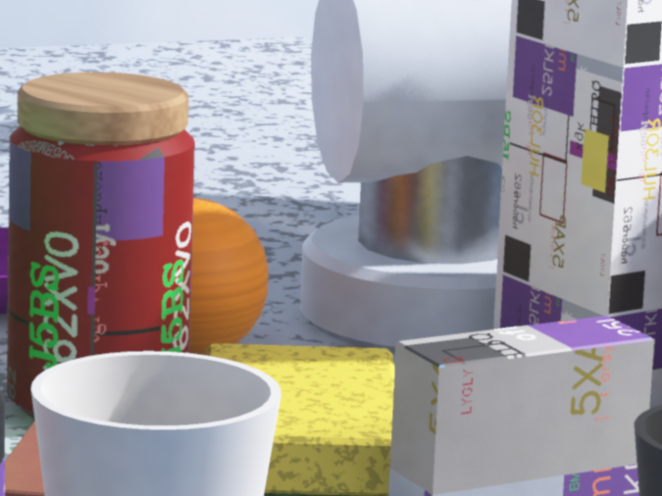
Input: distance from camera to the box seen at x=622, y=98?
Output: about 112.4cm
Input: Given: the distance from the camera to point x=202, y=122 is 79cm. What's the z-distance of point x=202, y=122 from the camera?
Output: 79cm
